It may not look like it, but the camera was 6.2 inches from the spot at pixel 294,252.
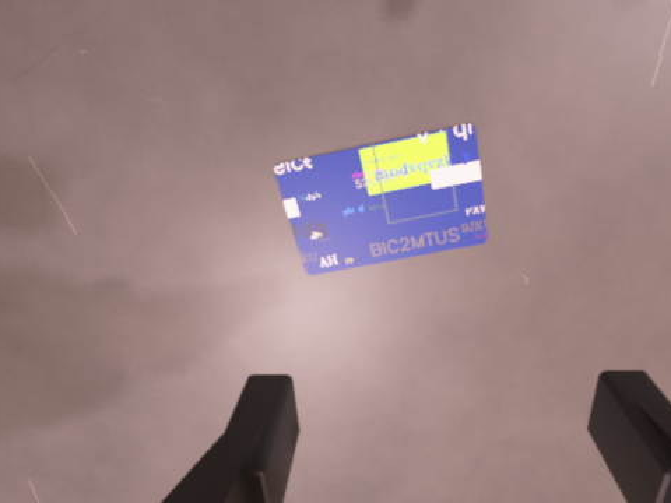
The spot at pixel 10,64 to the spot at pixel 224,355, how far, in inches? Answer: roughly 4.7 inches
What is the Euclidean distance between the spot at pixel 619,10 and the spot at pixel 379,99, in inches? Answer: roughly 2.9 inches
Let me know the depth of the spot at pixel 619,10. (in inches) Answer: roughly 4.6 inches
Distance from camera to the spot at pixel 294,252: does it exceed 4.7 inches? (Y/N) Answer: Y
